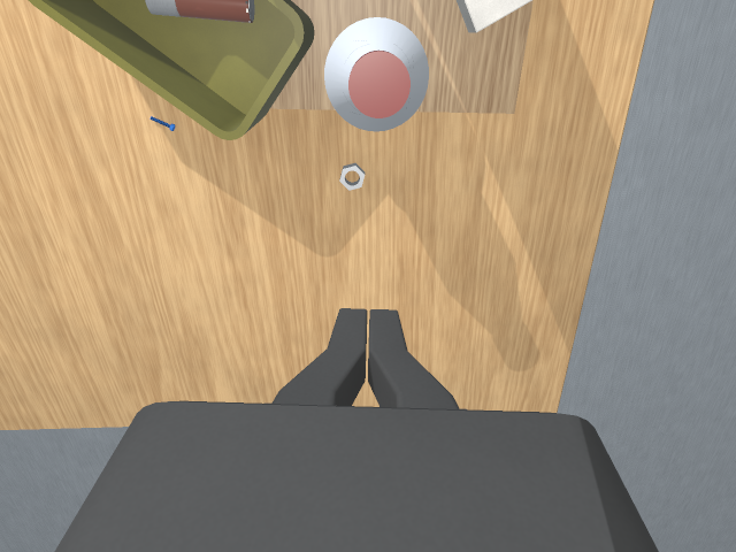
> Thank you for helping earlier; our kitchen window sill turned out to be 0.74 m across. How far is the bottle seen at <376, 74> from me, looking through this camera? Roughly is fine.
Approx. 0.21 m
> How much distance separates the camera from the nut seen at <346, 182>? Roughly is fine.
Approx. 0.39 m
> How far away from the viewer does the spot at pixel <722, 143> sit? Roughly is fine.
Approx. 1.16 m
